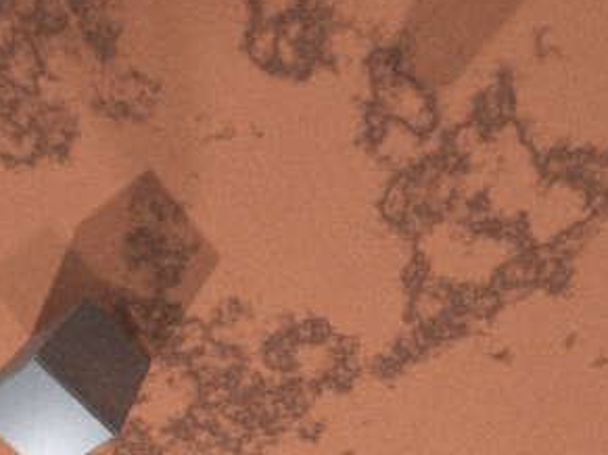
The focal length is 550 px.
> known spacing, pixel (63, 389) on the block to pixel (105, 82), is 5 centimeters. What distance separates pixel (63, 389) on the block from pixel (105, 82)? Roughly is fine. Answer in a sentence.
The answer is 5 centimeters.
